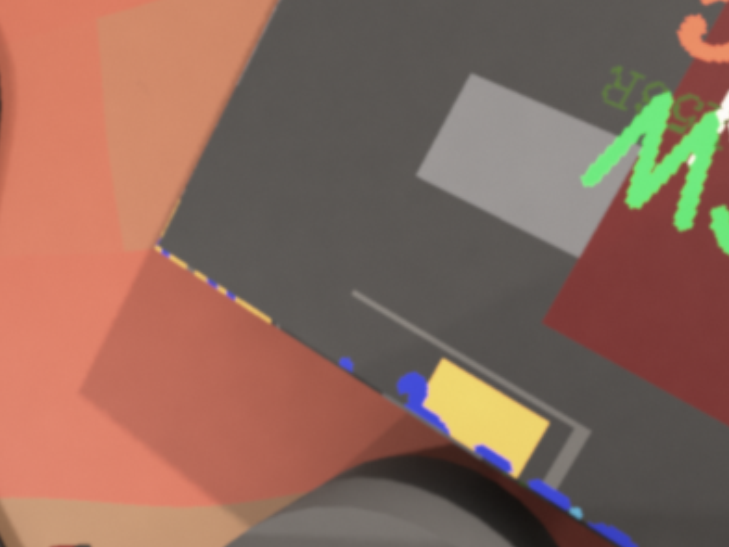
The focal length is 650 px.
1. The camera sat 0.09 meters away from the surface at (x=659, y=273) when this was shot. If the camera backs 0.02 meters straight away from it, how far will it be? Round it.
That would be 0.11 meters.
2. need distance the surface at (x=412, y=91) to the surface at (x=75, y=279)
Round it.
Straight line: 0.1 meters.
